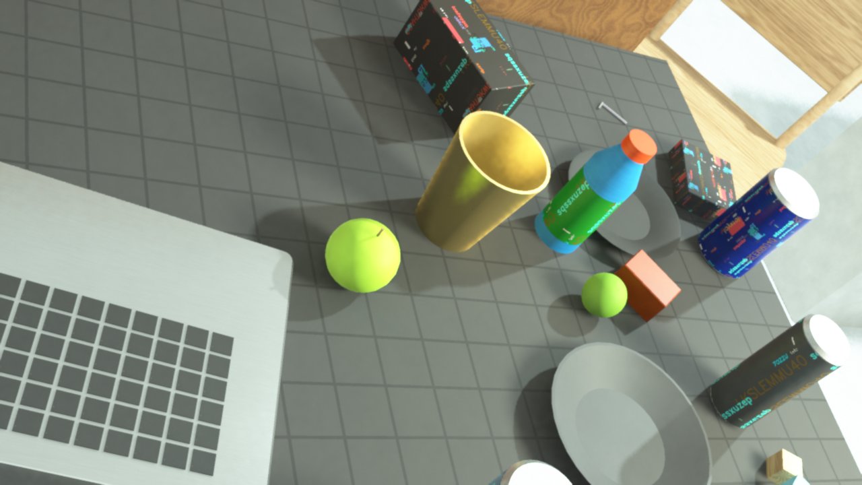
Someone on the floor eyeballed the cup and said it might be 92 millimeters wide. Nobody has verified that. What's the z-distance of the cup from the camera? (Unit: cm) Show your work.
True size ~ 7.9 cm
Edge pixels: (448, 147), (505, 218)
Apparent size = sqrt((505 - 448)**2 + (218 - 147)**2) = 91 px
Focal length ~ 1010 px
Depth = focal length * true size / apparent size = 1010 * 7.9 / 91 = 87.7 cm
